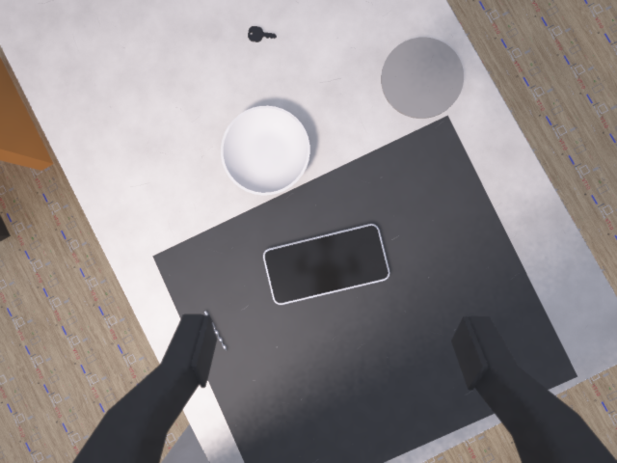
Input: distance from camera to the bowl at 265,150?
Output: about 437 millimeters
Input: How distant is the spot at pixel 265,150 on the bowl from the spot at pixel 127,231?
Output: about 209 millimeters
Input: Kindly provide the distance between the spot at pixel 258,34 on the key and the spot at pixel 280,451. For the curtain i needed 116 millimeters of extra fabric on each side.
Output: about 534 millimeters
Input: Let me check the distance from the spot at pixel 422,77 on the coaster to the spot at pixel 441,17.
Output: about 82 millimeters
